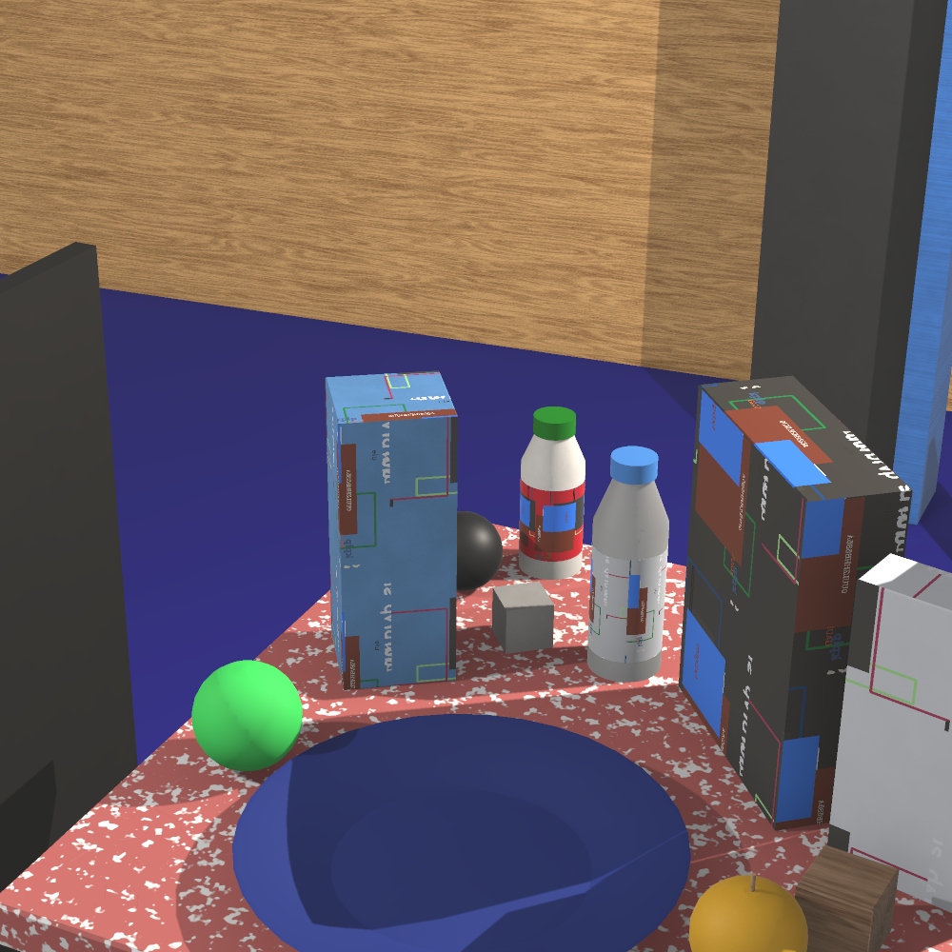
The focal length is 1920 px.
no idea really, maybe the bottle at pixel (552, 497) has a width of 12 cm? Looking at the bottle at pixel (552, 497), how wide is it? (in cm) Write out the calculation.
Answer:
Depth ≈ 136.7 cm
Opposite edges: (520, 492), (583, 494)
Size in pixels = √((583 − 520)² + (494 − 492)²) = 63 px
Physical size = depth × size in pixels ÷ focal length = 136.7 × 63 ÷ 1920 = 4.5 cm
